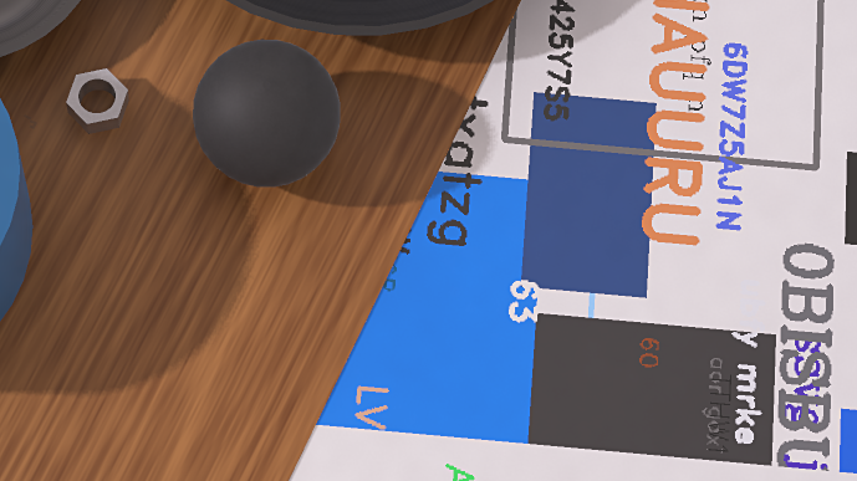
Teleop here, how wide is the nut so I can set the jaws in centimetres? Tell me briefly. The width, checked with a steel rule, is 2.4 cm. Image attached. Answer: 2.4 centimeters wide.
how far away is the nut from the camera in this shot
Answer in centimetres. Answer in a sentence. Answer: The camera is 116.2 centimeters from the nut.
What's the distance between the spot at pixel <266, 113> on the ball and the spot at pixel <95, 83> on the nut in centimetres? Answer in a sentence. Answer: It comes to 9 centimeters.
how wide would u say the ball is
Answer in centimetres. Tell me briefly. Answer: 5.6 centimeters
